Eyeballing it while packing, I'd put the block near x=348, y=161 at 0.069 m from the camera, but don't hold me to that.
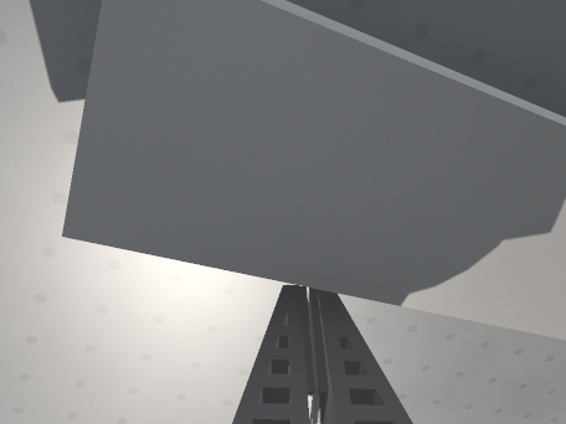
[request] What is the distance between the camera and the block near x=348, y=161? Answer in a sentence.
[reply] It's roughly 0.082 m from the lens.
